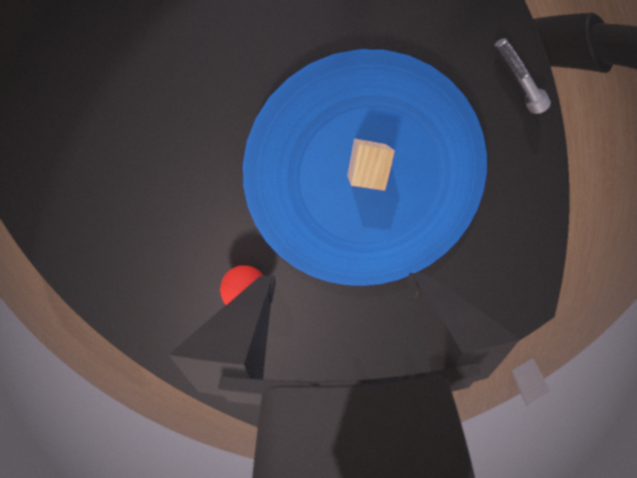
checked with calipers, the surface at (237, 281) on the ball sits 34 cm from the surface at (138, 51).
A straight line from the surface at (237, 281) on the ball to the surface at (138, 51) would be 34 cm long.
